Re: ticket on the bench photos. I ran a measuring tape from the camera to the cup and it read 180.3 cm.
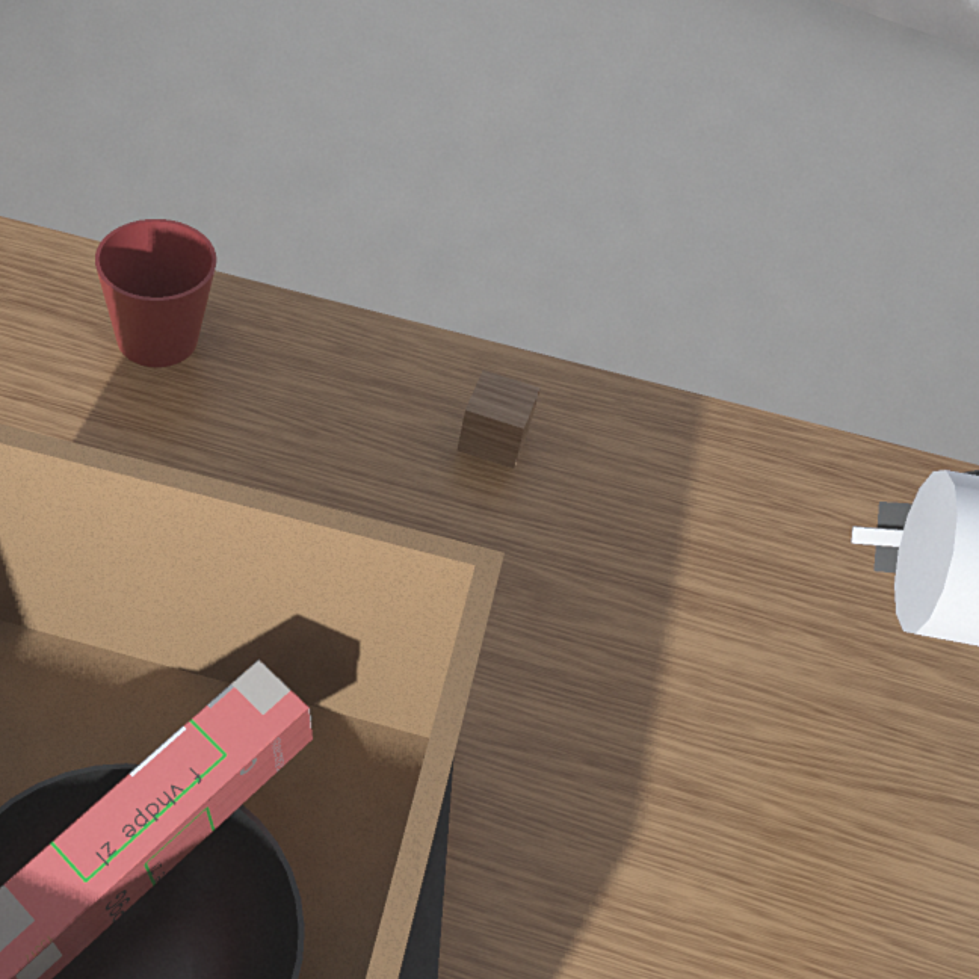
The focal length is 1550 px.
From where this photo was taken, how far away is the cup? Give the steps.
Depth = 180.3 cm (as stated)
So the depth is 180.3 cm.
